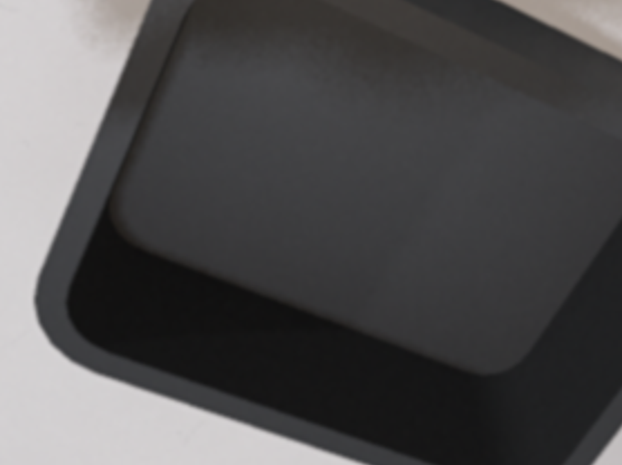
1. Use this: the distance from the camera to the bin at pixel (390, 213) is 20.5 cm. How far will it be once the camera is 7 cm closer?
13.5 cm
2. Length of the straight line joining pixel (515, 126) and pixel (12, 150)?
Approximately 11.2 cm
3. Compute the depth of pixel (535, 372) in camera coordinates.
Approximately 21.8 cm
